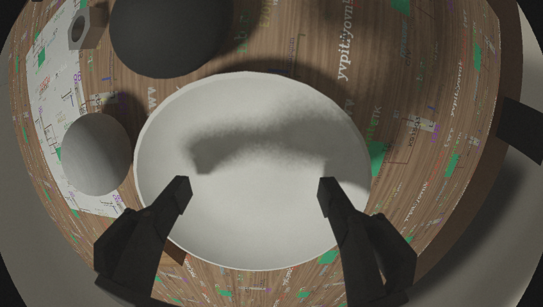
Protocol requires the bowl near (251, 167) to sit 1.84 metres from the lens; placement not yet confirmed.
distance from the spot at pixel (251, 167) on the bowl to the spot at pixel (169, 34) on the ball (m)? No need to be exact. 0.11
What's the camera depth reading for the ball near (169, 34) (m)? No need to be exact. 0.05
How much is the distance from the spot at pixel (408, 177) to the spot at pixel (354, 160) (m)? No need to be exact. 0.1
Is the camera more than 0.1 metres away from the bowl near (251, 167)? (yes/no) yes
